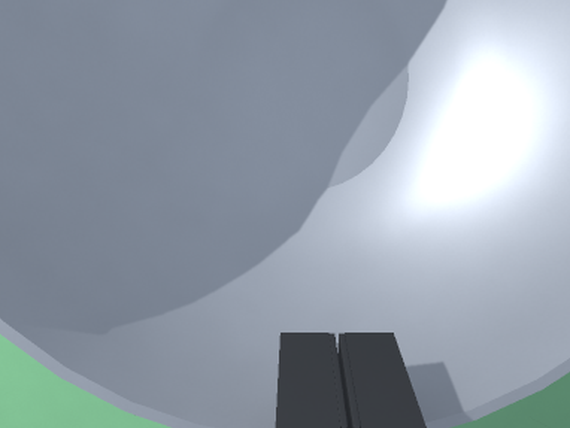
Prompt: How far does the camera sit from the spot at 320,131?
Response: 16 centimetres

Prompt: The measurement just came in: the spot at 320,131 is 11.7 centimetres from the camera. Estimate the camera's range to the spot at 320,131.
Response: 11.7 centimetres

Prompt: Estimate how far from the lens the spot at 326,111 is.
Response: 11.7 centimetres

